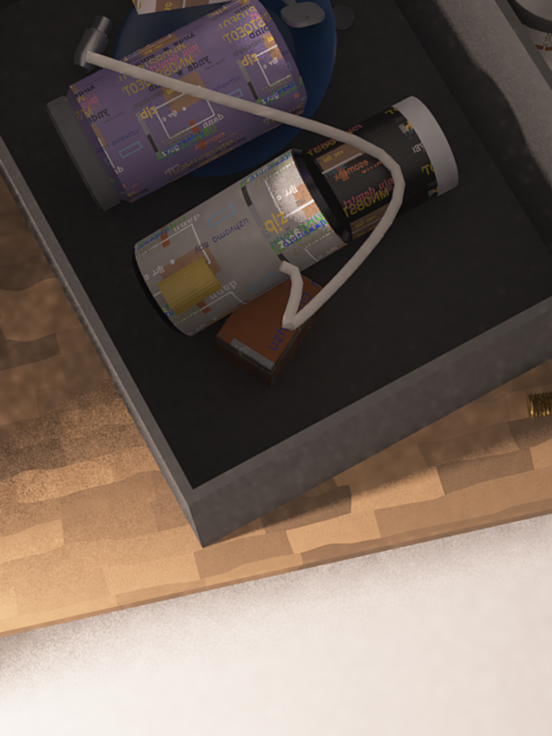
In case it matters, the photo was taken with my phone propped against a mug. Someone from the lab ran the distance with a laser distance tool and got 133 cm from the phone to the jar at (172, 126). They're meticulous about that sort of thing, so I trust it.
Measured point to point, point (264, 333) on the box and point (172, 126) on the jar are 18 cm apart.
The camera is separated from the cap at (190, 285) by 127 cm.
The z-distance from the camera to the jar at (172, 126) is 133 cm.
